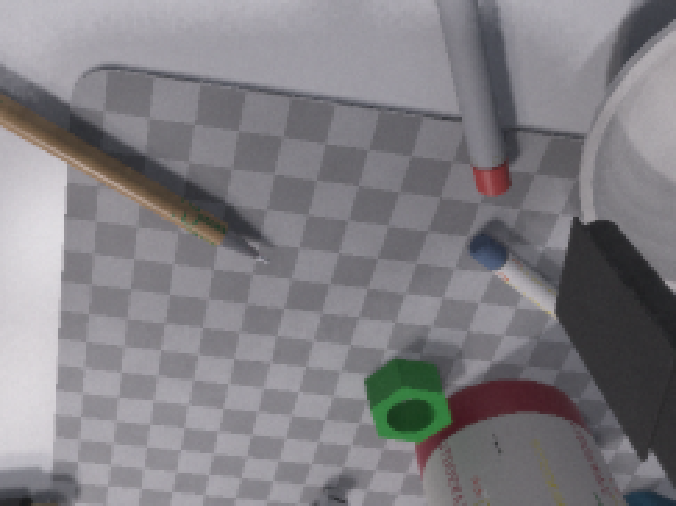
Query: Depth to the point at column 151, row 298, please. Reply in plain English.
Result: About 23.5 centimeters from the camera.
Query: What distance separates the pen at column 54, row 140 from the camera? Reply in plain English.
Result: Depth: 18.8 centimeters.
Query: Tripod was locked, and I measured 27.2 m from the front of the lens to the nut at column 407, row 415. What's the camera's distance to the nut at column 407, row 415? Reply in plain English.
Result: Roughly 27.2 centimeters. The 27.2 m figure must have the wrong number or unit.
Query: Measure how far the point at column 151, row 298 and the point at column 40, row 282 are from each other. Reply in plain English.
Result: It comes to 3.7 centimeters.
